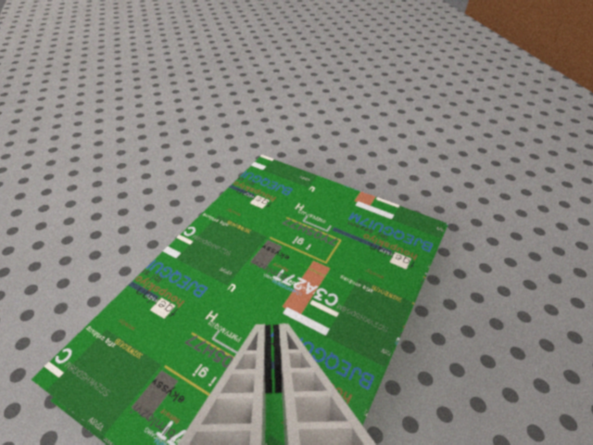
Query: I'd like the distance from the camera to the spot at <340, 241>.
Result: 0.22 m
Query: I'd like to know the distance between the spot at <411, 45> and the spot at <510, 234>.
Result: 0.269 m
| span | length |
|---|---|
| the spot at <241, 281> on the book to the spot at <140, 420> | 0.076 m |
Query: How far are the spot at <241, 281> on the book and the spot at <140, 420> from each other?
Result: 0.076 m
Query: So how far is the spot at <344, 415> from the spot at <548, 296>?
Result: 0.204 m
